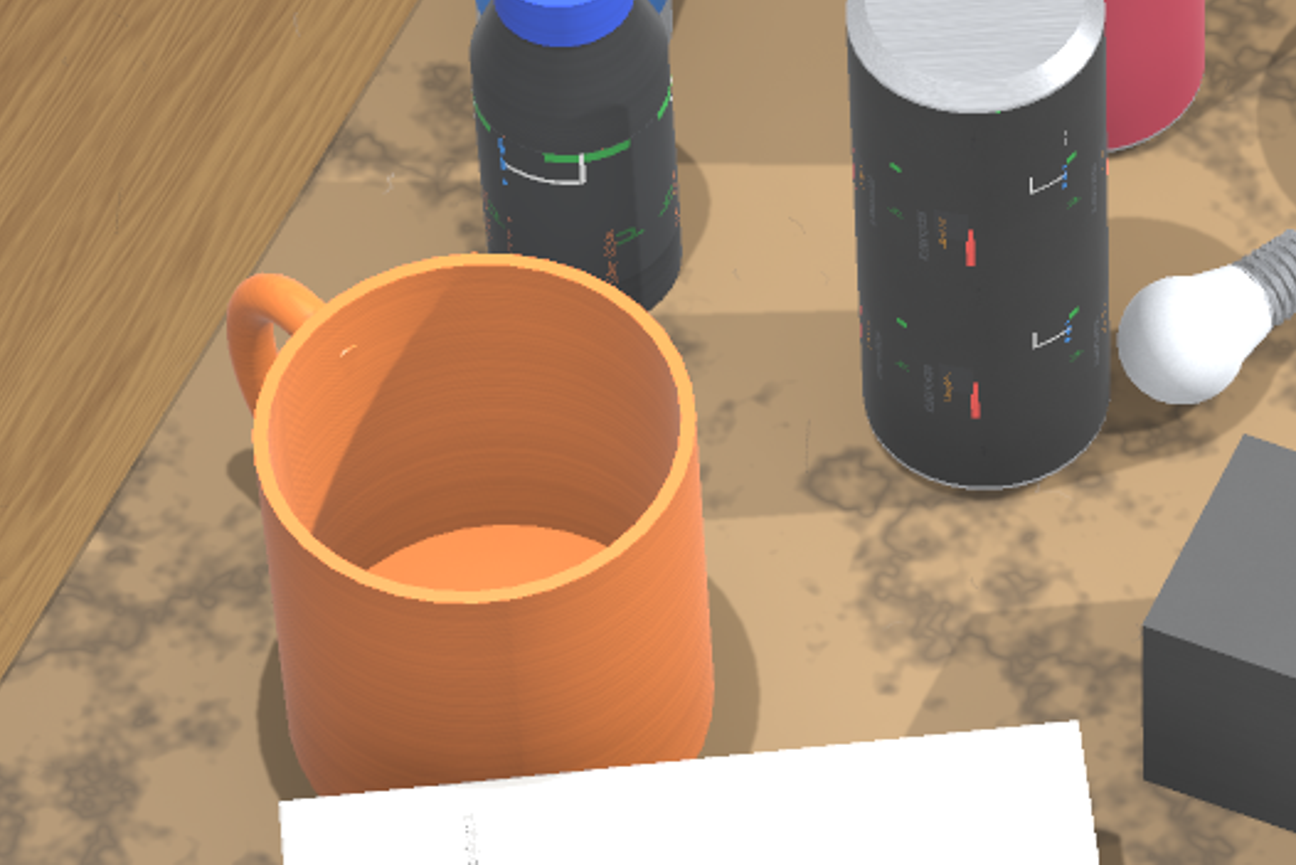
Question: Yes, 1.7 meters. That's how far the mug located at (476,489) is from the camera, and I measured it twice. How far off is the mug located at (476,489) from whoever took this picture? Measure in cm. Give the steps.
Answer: Depth = 170.0 cm (as stated)
No estimate is needed, so the answer is 170.0 cm.
